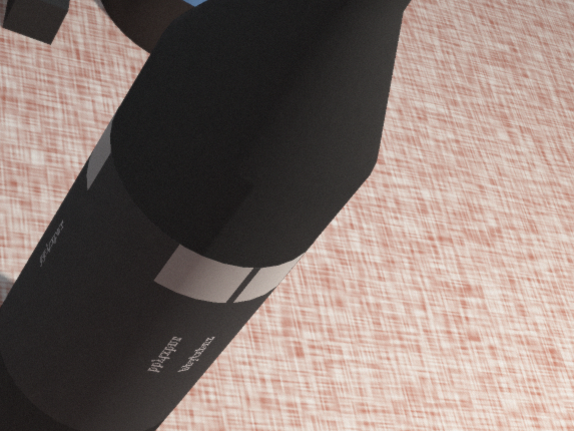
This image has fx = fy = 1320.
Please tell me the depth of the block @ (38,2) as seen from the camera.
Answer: 62.4 cm
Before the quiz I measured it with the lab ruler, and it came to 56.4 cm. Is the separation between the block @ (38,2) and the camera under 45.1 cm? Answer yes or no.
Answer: No
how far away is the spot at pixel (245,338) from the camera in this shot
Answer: 53.4 cm
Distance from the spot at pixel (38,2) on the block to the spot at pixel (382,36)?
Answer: 27.2 cm
